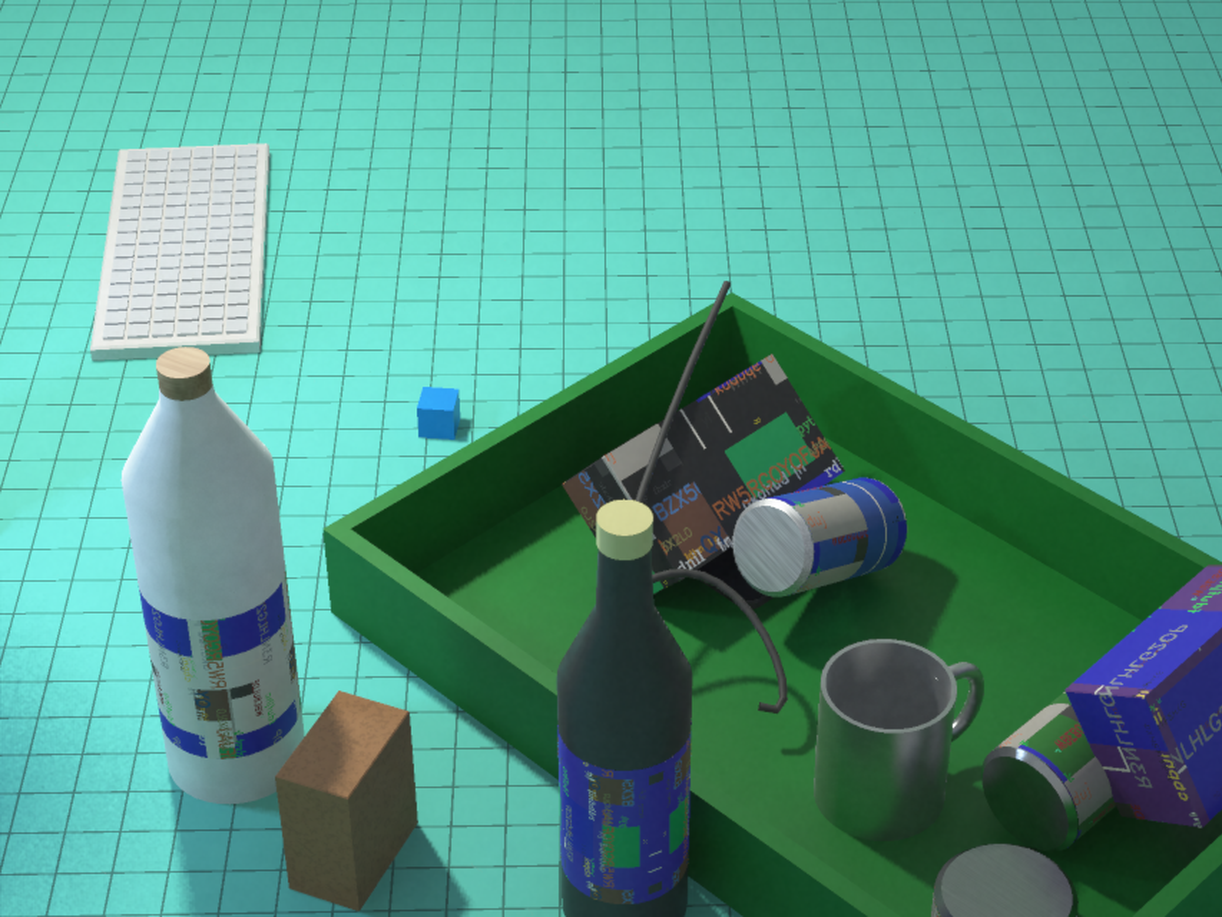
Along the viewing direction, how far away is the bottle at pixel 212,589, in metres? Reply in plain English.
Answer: Approximately 1.42 m.
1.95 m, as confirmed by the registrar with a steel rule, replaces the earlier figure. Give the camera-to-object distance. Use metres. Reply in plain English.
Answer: You said it's 1.95 m.
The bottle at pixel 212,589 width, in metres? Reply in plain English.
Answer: 0.12 m wide.
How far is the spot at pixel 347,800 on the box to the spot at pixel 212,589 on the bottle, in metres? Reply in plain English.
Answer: It comes to 0.2 m.
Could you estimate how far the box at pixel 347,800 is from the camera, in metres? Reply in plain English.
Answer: It's 1.92 m away.
